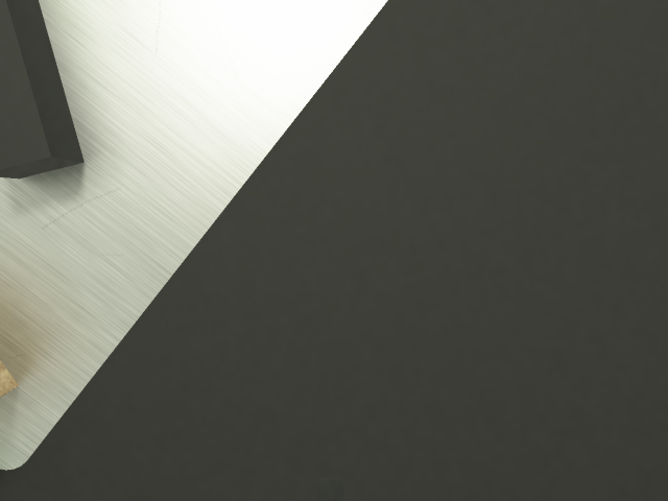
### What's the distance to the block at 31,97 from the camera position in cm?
20.4cm

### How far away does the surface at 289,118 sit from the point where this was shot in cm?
23.3cm

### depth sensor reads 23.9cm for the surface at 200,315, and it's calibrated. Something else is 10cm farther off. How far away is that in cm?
33.9cm

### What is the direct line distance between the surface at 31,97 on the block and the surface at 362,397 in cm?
17.1cm

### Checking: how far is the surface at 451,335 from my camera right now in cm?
24.1cm

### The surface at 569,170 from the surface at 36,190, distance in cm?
21.8cm

